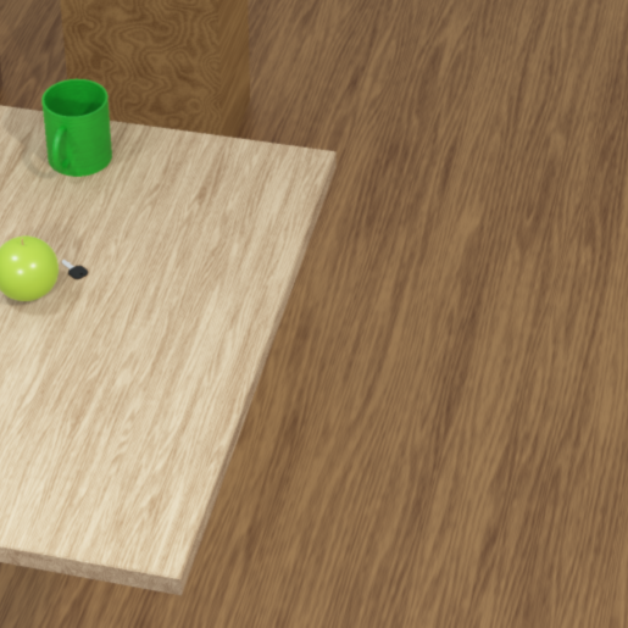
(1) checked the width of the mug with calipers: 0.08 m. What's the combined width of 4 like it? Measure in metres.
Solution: 0.32 m
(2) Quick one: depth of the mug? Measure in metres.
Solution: 2.71 m
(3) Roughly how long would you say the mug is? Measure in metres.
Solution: 0.13 m
